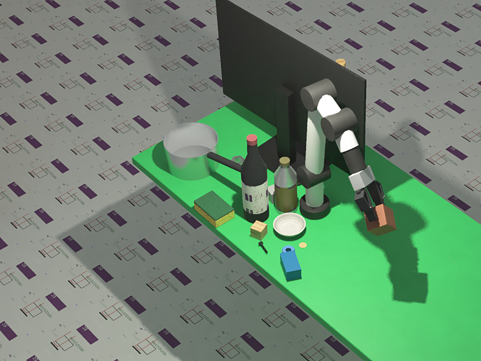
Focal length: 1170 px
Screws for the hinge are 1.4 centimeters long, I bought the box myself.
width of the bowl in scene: 9 centimeters.
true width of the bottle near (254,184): 7 centimeters.
